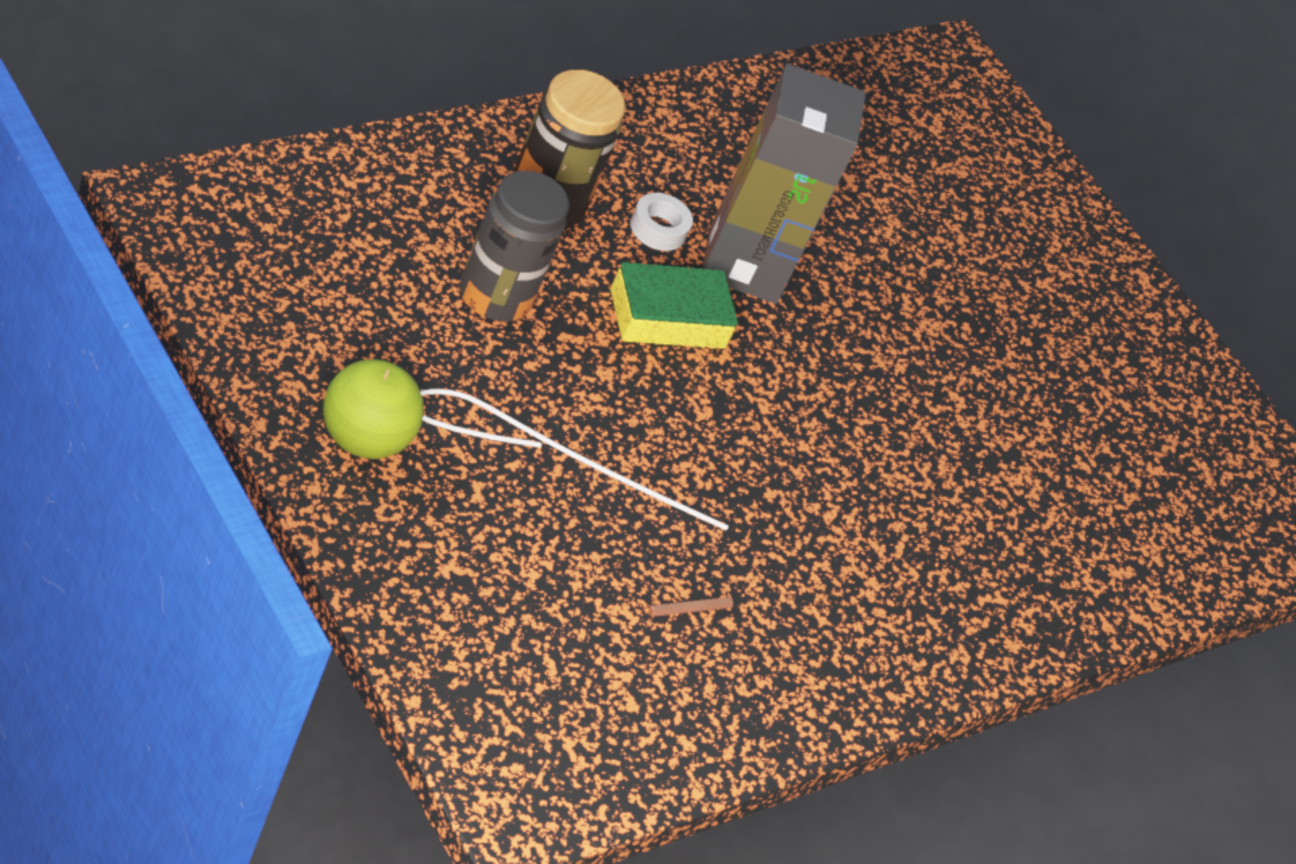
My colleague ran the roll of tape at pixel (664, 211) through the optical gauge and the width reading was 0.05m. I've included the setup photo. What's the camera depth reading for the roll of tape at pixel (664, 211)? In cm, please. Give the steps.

Real span ≈ 5.0 cm, as given
Edge pixels: (636, 209), (686, 234)
Span in pixels = √((686 − 636)² + (234 − 209)²) = 56 px
Focal length ≈ 2790 px
Distance = focal length × real span / span in pixels = 2790 × 5.0 / 56 = 249.1 cm
